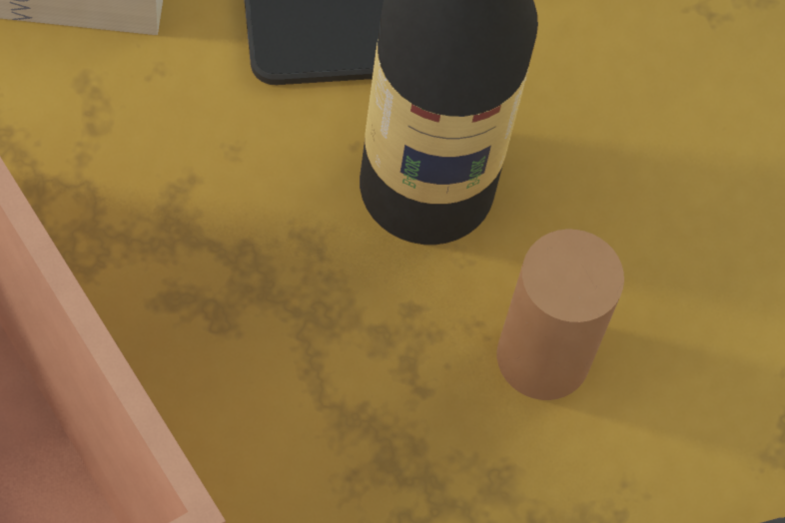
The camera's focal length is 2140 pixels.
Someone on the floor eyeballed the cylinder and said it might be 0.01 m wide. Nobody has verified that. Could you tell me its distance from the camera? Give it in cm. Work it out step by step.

True size ≈ 3.8 cm
Edges: (513, 299), (605, 330)
Size in pixels = √((605 - 513)² + (330 - 299)²) = 97 px
Distance from the camera = focal length · true size / size in pixels = 2140 · 3.8 / 97 = 83.8 cm
